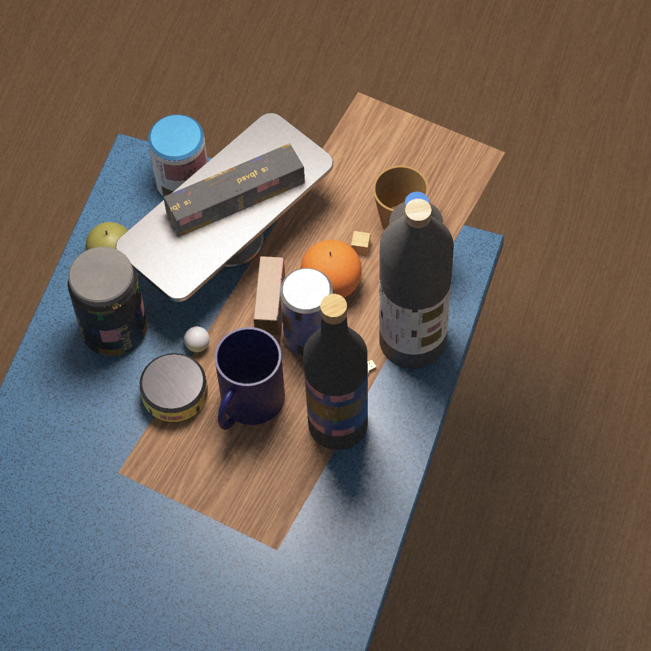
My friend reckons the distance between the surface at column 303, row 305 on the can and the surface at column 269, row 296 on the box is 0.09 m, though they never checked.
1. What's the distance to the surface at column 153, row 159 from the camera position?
approximately 2.4 m
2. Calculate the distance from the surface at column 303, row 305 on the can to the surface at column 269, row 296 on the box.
approximately 0.08 m
